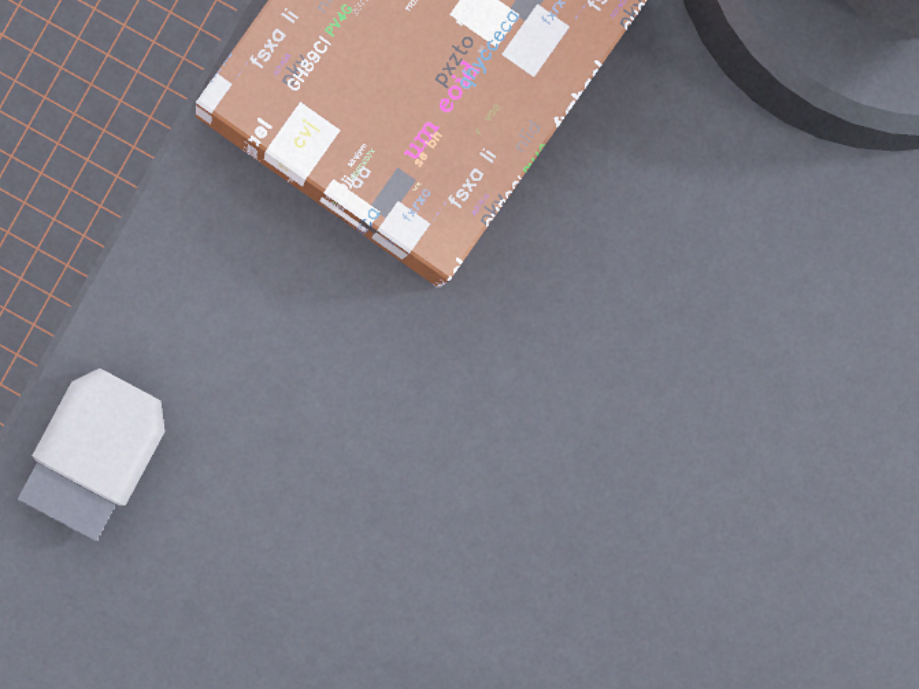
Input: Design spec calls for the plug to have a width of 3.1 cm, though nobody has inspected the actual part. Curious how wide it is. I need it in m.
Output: Around 0.025 metres.
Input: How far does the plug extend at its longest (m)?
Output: Around 0.036 metres.
